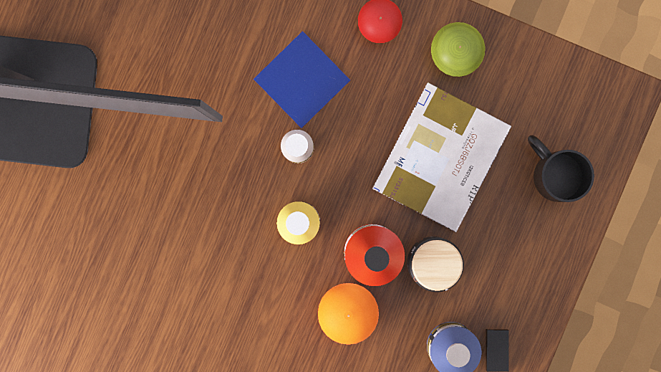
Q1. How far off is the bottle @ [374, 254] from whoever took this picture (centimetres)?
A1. Relative to the camera, the bottle @ [374, 254] sits at a depth of 210 cm.

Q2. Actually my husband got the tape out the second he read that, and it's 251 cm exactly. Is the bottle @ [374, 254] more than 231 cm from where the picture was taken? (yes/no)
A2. Yes

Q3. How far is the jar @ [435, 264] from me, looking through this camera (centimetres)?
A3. The distance from the camera to the jar @ [435, 264] is 274 cm.

